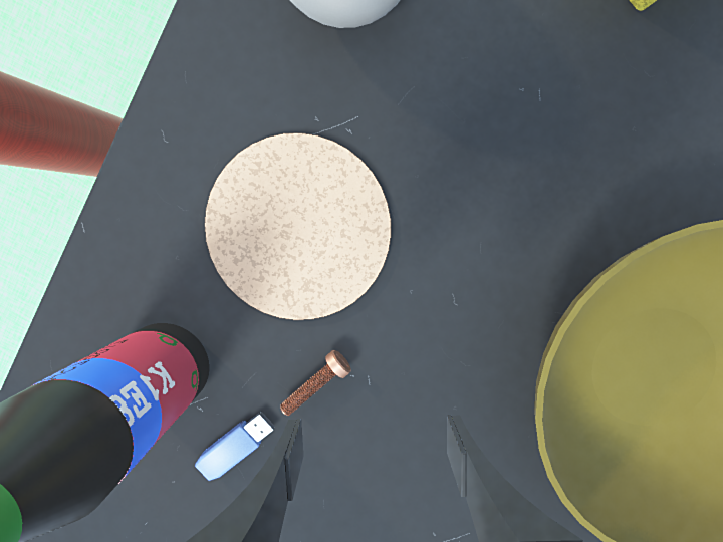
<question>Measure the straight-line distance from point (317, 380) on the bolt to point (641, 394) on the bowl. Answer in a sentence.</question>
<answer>The straight-line distance between point (317, 380) on the bolt and point (641, 394) on the bowl is 18 cm.</answer>
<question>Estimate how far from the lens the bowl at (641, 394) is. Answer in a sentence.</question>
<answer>In camera coordinates, the bowl at (641, 394) has a depth of 22 cm.</answer>
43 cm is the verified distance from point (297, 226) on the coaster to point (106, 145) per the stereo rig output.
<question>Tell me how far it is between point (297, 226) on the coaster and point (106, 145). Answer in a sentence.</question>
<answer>The Euclidean distance from point (297, 226) on the coaster to point (106, 145) measures 43 cm.</answer>
